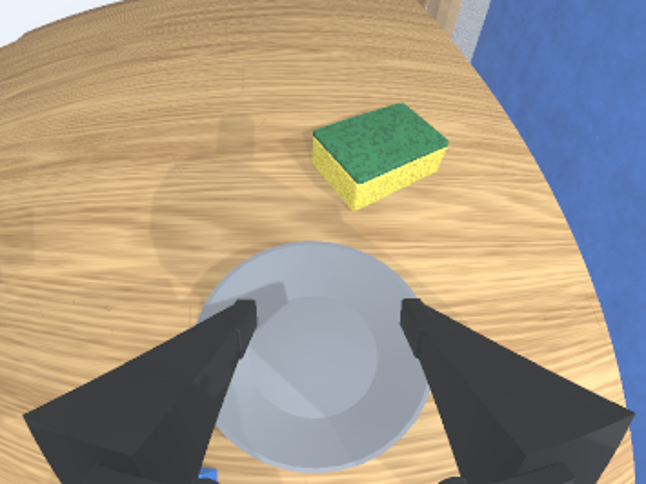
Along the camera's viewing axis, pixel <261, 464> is 16.9 cm out.
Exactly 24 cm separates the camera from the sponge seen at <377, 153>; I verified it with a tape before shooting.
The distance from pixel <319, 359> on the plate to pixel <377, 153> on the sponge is 15.1 cm.
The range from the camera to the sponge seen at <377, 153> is 24 cm.
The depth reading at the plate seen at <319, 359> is 19.1 cm.
